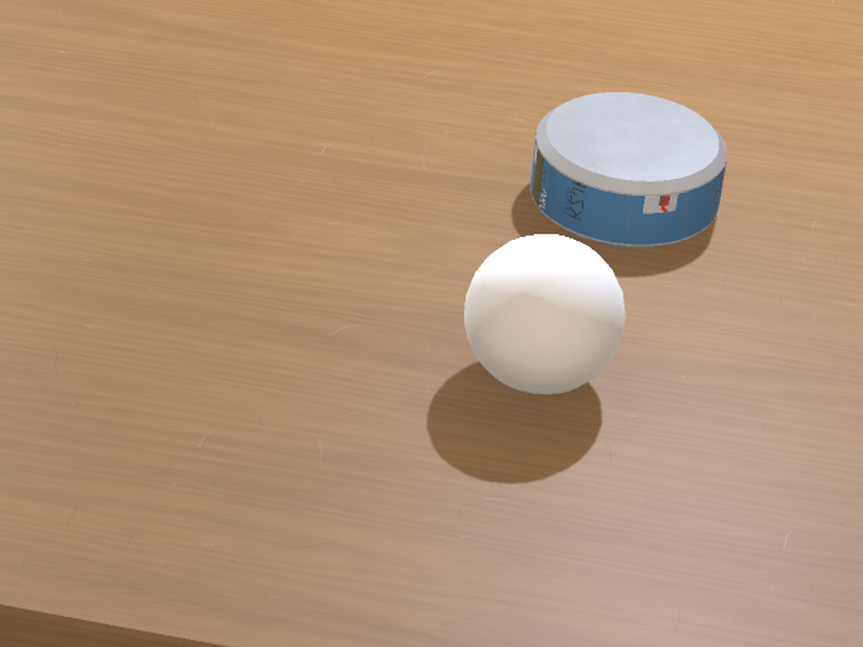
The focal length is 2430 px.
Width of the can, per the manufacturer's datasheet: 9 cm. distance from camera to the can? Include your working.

Physical size ≈ 9.0 cm (given)
Endpoints: (534, 158), (721, 182)
Apparent size = √((721 - 534)² + (182 - 158)²) = 189 px
Distance from the camera = focal length × physical size / apparent size = 2430 × 9.0 / 189 = 115.7 cm
